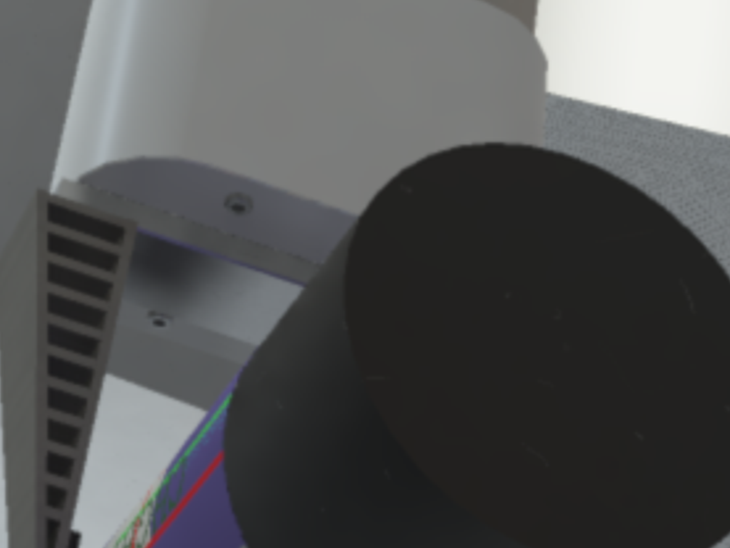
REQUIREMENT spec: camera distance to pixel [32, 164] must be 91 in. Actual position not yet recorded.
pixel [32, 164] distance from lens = 70 in.
